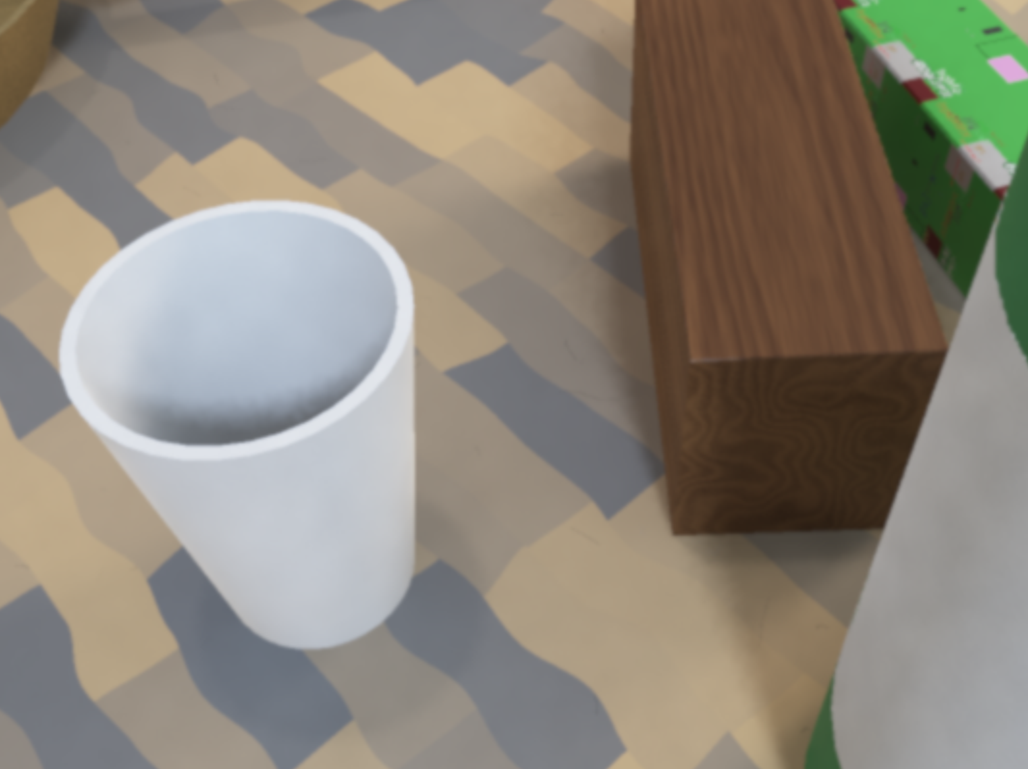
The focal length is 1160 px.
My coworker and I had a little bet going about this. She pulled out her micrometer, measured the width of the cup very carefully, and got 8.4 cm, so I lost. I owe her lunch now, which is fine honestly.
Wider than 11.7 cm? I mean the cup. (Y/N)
N
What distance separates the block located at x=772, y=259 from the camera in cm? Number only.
33.7
